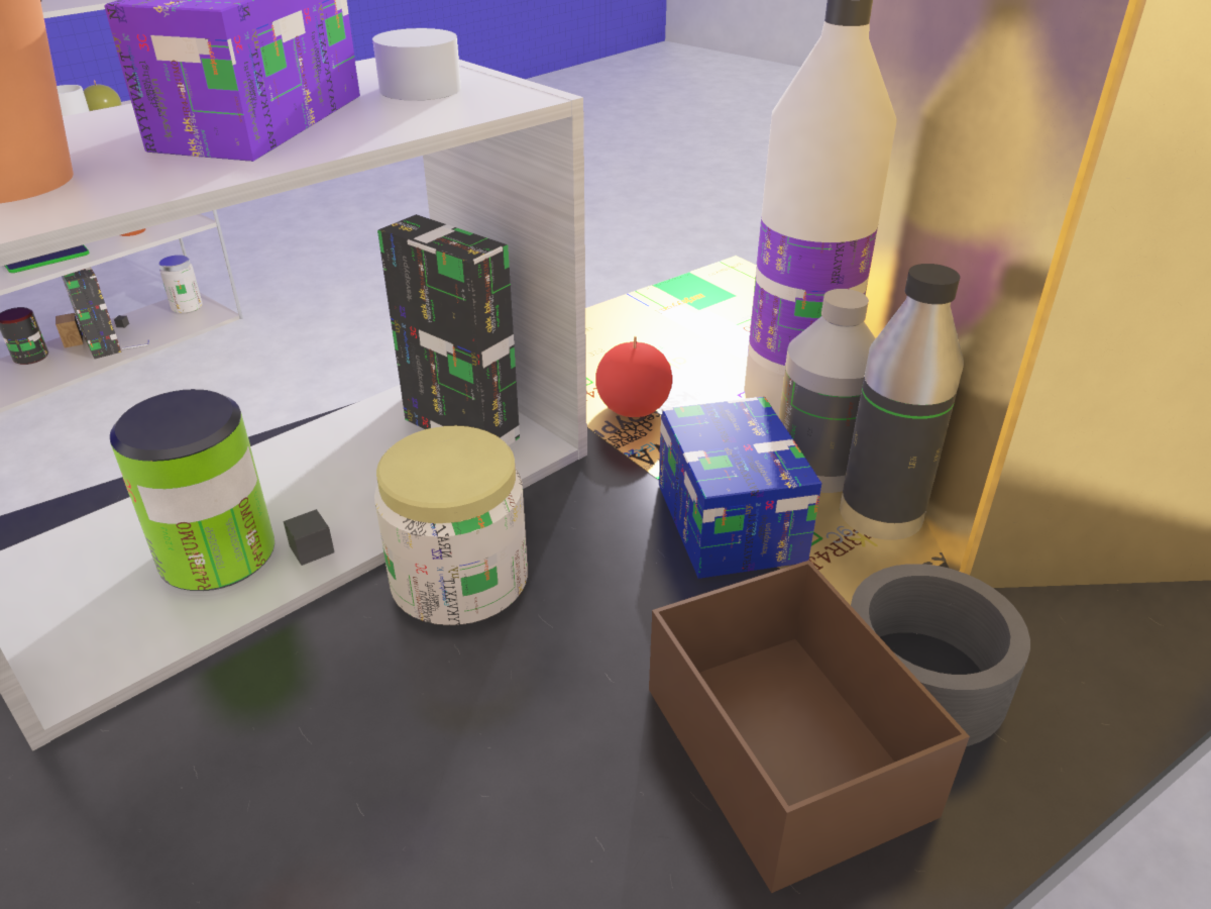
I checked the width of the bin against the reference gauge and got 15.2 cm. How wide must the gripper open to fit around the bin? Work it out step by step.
Real span ≈ 15.2 cm (from the question)
So the width is 15.2 cm.
